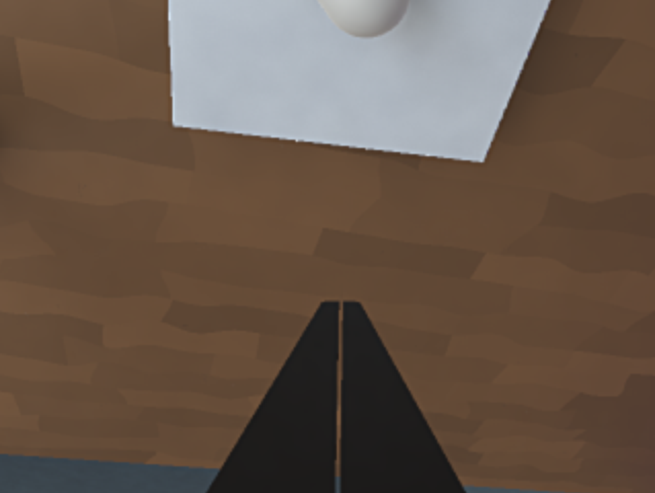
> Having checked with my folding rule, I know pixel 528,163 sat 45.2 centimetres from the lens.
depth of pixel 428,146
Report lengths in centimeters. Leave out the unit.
40.7
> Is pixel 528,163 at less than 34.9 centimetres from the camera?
no
